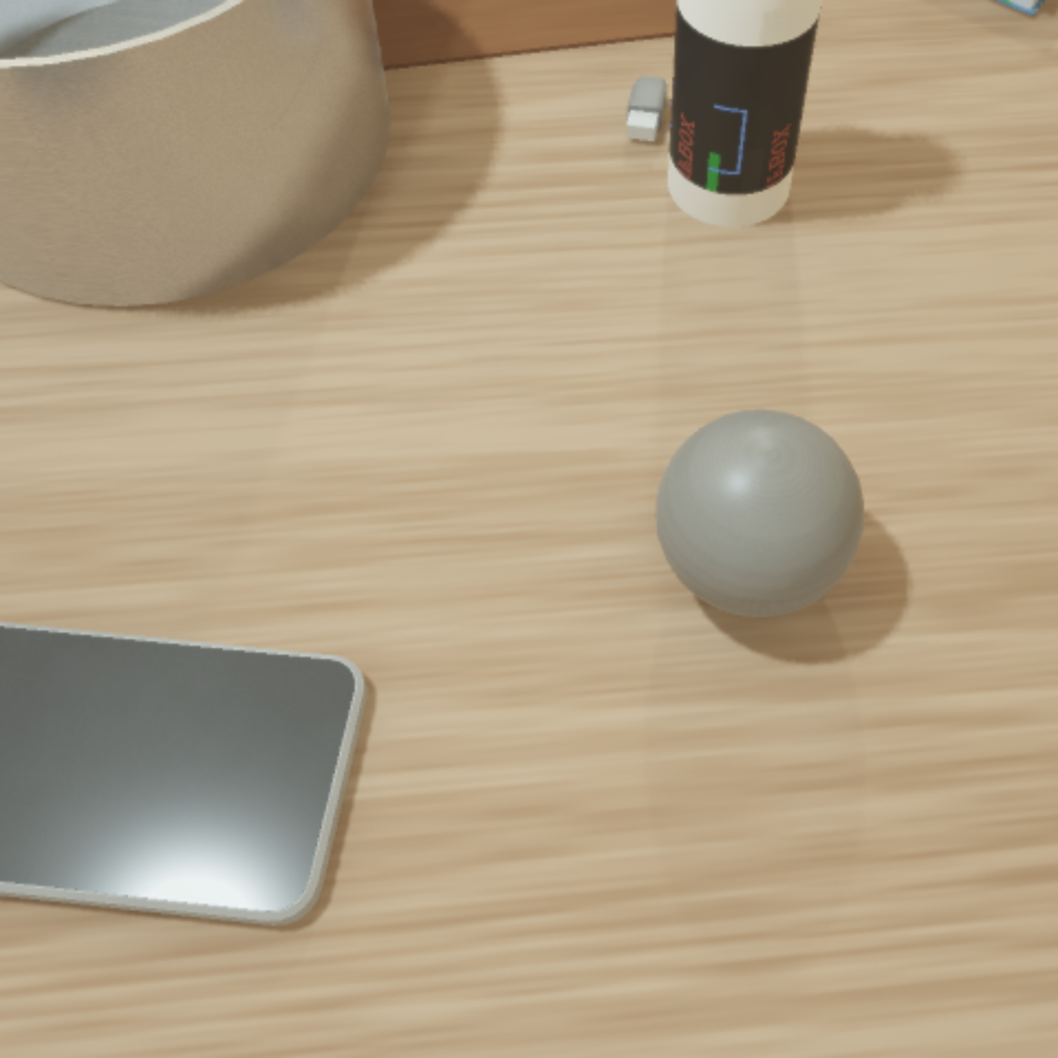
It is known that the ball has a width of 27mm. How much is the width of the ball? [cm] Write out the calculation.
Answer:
Physical span = 2.7 cm (given)
Answer: 2.7 cm
